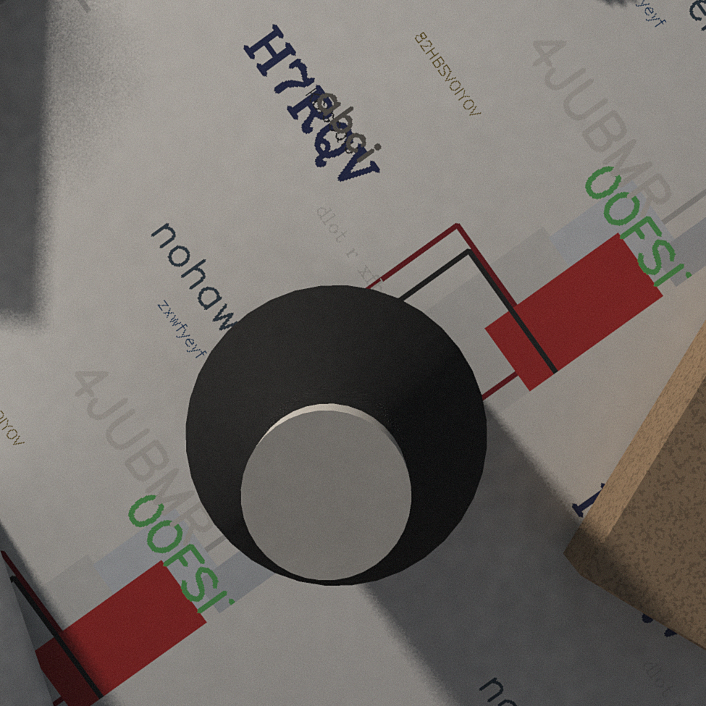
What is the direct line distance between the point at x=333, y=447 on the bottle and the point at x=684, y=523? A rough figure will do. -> Approx. 0.28 m.
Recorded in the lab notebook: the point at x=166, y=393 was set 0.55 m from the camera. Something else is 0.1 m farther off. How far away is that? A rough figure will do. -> 0.65 m.
